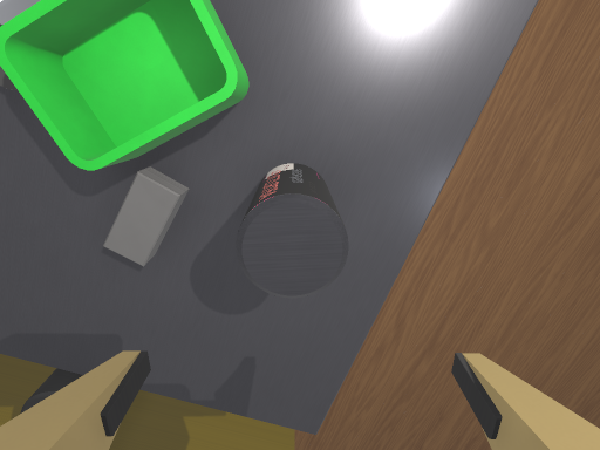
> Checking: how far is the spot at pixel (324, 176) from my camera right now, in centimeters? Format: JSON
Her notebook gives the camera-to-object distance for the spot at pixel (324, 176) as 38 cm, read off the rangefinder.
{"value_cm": 38}
